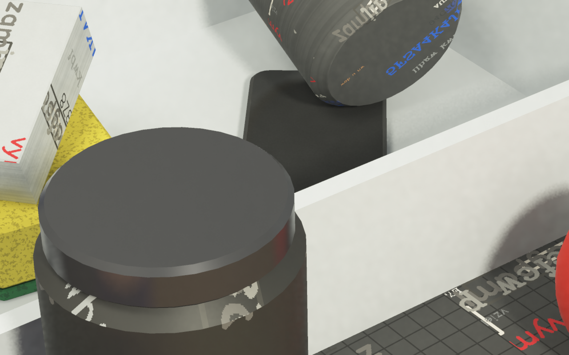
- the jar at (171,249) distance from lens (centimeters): 46.4
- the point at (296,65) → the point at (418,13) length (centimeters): 6.3
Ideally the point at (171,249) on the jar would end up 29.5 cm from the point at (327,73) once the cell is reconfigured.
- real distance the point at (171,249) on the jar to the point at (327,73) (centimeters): 28.6
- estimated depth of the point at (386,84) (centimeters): 76.9
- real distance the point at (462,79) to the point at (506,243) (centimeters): 15.1
